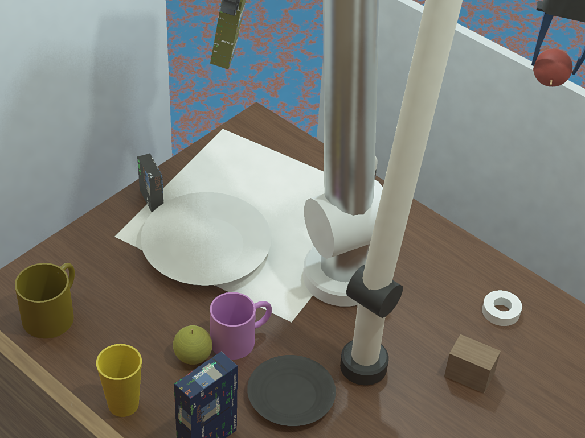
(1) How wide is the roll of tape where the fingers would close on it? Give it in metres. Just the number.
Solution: 0.06
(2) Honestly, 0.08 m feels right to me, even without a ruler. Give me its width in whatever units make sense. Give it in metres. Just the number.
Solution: 0.06
